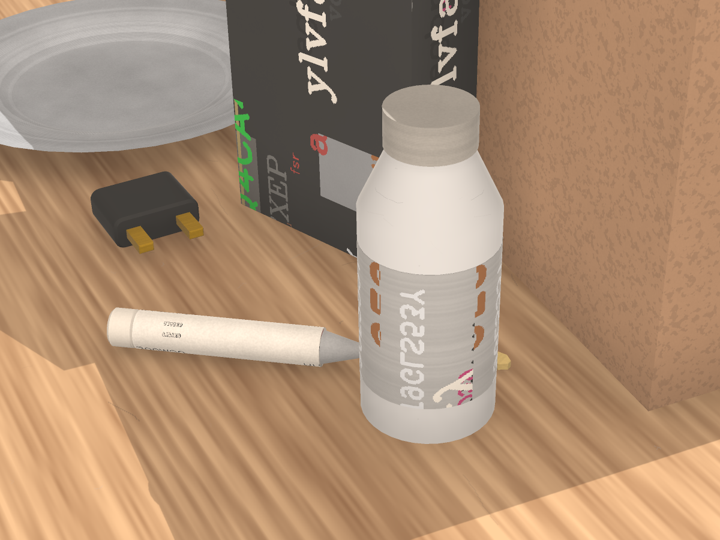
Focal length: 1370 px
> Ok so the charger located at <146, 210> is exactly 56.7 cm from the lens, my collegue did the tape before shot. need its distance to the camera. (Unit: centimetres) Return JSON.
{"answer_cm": 56.7}
